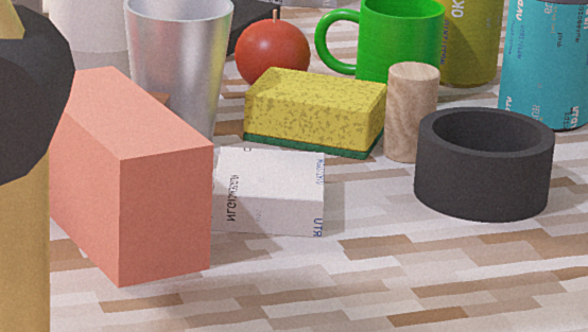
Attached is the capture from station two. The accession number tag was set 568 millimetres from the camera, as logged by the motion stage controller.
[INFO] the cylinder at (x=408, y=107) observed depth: 1101 millimetres
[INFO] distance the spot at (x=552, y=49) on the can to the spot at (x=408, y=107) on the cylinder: 137 millimetres
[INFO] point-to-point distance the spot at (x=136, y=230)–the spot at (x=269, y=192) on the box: 116 millimetres
